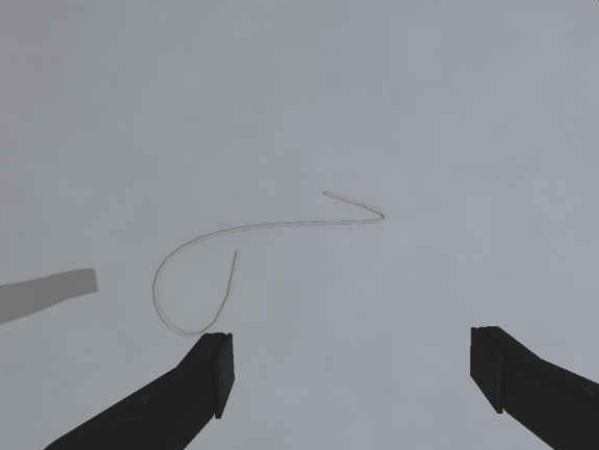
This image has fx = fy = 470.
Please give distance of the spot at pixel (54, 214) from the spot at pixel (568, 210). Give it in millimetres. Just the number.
510

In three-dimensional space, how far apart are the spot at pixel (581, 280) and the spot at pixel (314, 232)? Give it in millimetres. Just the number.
294

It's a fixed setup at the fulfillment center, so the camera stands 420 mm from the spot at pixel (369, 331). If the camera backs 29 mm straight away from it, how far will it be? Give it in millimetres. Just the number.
449

